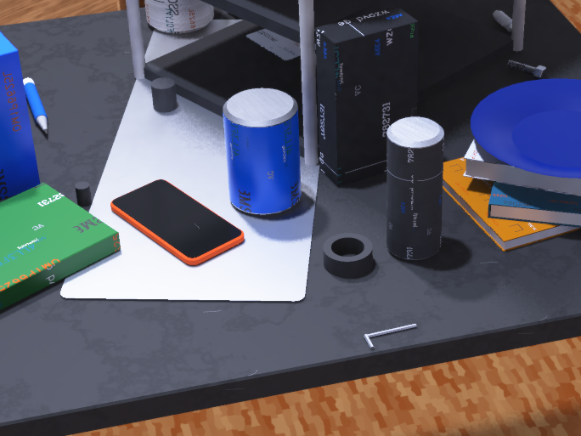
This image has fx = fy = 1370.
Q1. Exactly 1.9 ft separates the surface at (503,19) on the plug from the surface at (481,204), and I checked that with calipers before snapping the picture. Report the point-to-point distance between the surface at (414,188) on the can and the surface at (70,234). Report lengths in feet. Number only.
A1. 1.5

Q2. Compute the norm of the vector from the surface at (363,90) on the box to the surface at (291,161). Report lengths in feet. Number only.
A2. 0.5

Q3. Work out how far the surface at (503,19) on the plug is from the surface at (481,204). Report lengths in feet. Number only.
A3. 1.9

